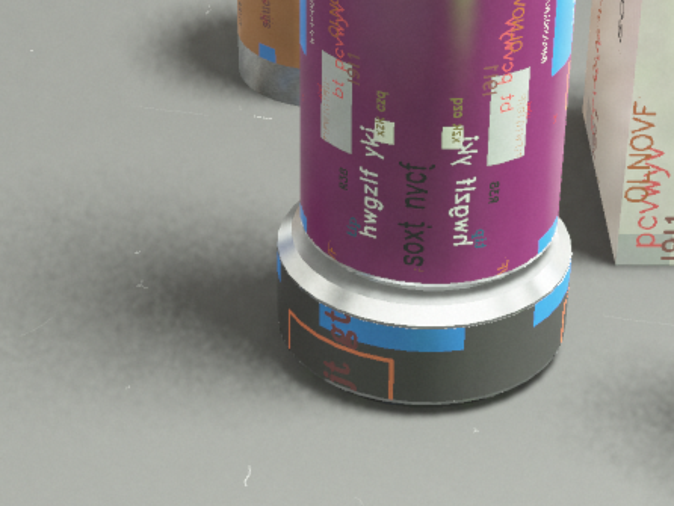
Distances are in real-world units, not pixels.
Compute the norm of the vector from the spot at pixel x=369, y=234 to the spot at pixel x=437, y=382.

About 47 millimeters

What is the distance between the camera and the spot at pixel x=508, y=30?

About 528 millimeters

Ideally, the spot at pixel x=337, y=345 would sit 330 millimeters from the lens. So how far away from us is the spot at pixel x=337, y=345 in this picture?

About 578 millimeters

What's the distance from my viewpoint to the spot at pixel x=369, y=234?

About 563 millimeters

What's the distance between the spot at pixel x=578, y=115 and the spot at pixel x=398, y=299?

About 181 millimeters

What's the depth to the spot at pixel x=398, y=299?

About 568 millimeters

